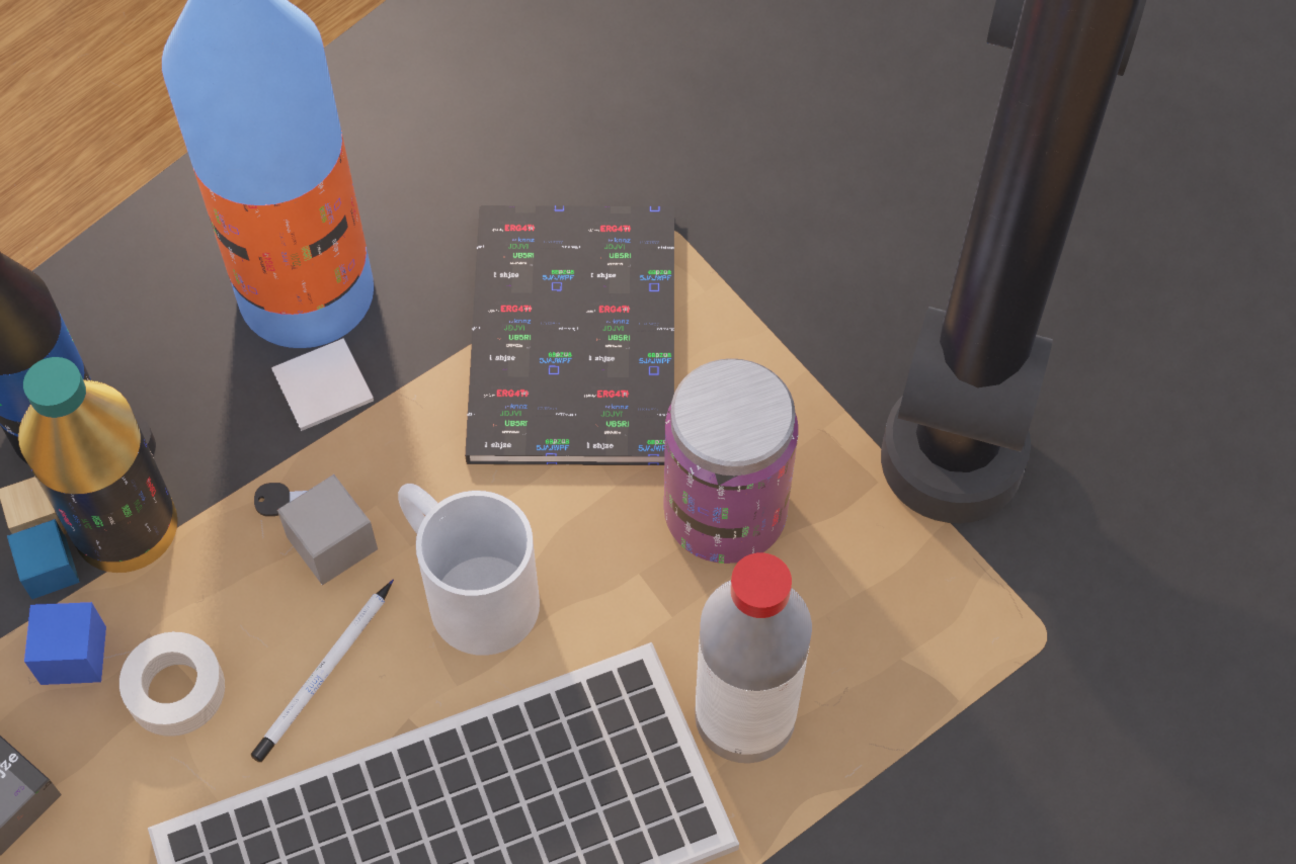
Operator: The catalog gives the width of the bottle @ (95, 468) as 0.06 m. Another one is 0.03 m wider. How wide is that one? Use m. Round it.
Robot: 0.09
